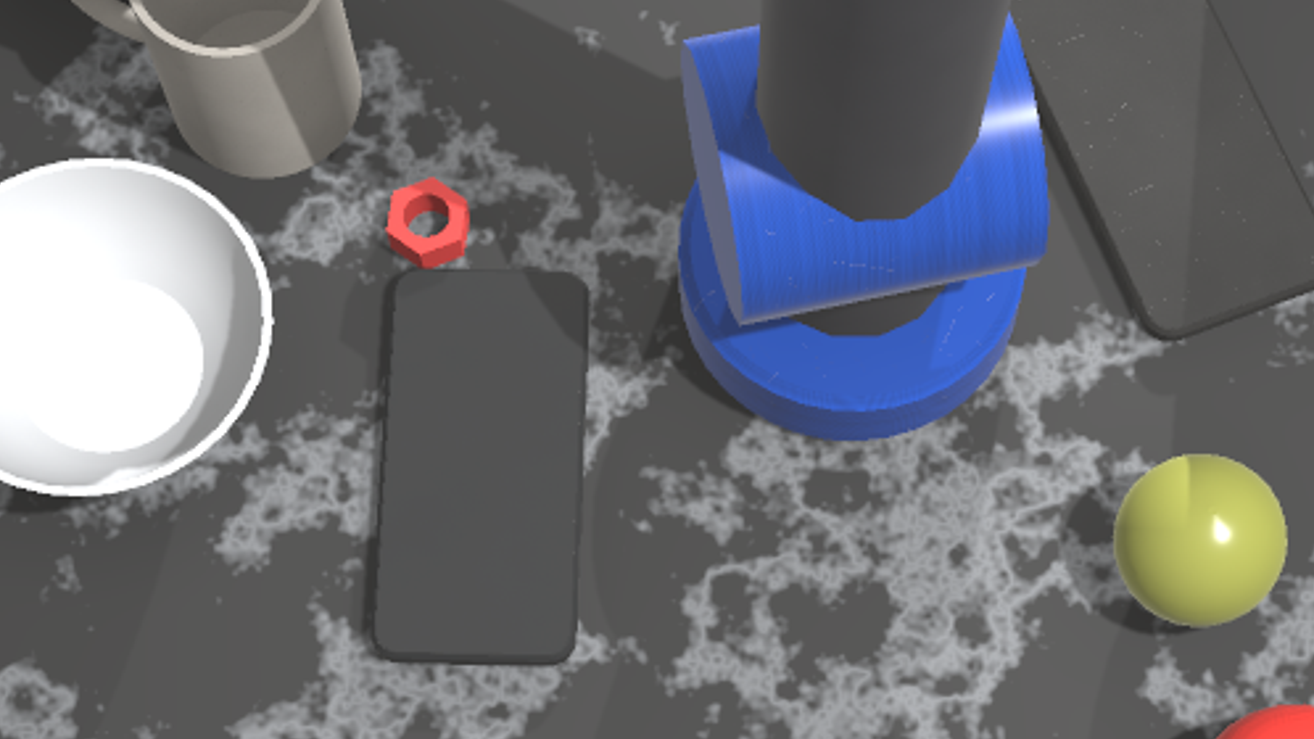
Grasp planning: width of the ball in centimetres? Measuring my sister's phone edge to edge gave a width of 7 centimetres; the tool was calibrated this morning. I'd estimate 5.5cm.
